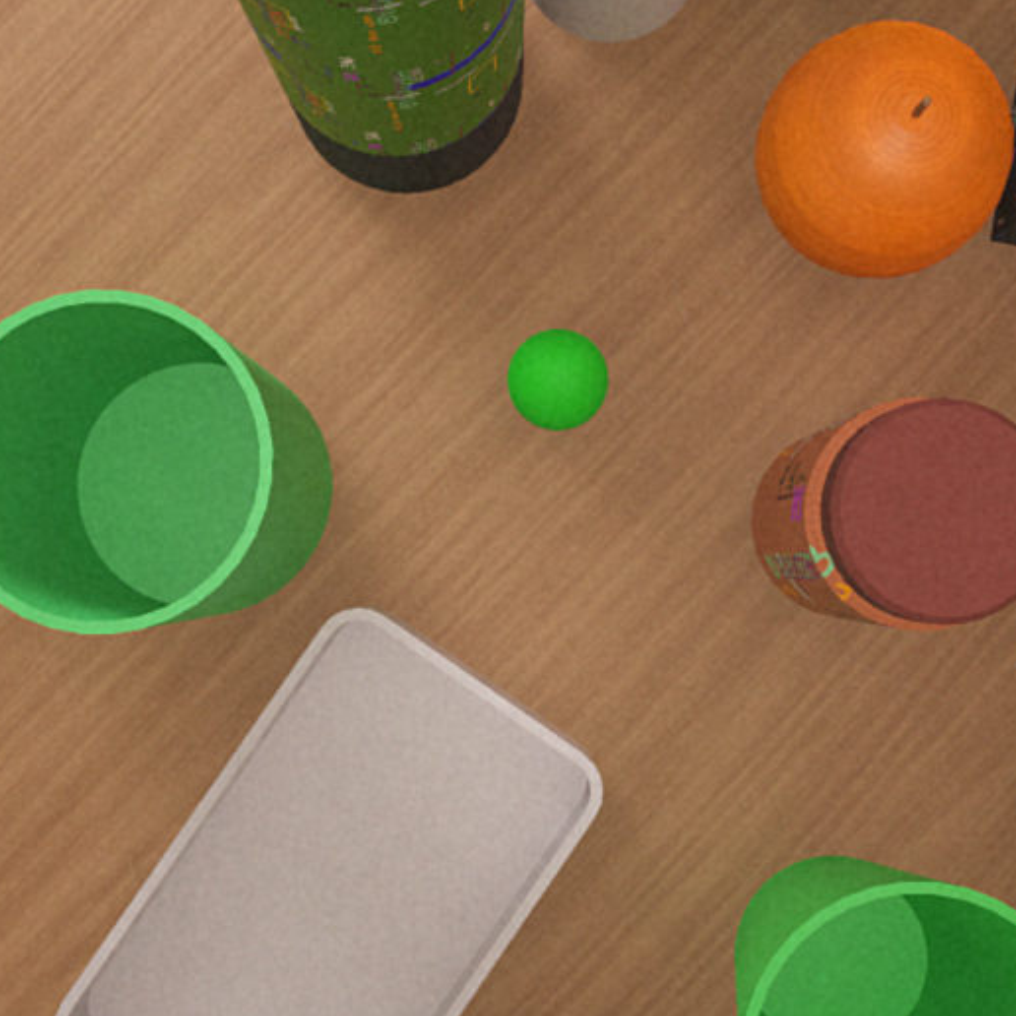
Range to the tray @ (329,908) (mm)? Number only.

416

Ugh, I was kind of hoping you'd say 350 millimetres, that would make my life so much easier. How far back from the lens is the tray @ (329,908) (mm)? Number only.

416

